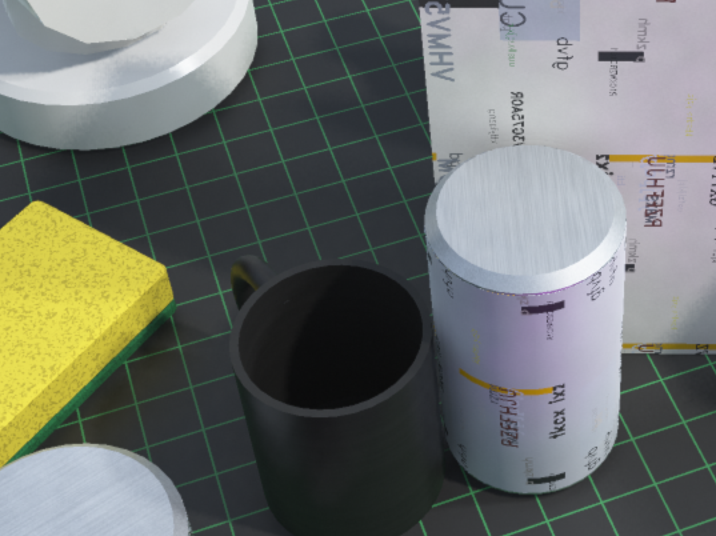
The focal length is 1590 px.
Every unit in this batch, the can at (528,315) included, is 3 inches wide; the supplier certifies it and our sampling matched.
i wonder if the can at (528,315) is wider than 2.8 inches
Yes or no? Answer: yes
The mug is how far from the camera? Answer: about 28.2 inches
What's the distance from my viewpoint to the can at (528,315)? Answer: about 24 inches
